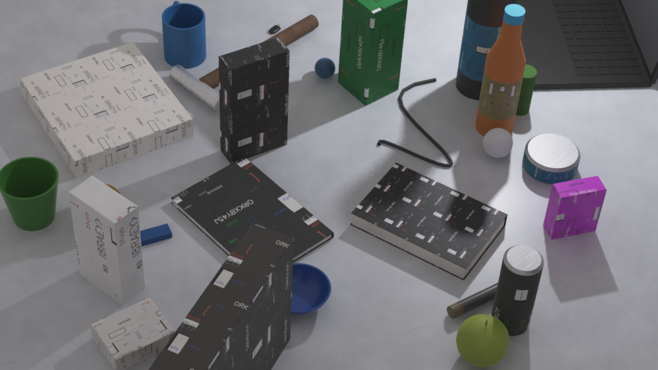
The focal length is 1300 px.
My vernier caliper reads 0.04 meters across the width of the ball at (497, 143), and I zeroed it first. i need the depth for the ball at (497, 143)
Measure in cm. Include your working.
Actual size = 4.0 cm (given)
Edges: (483, 142), (512, 142)
Size in the image = 512 - 483 = 29 px
Distance = focal length · actual size / size in the image = 1300 · 4.0 / 29 = 179.3 cm
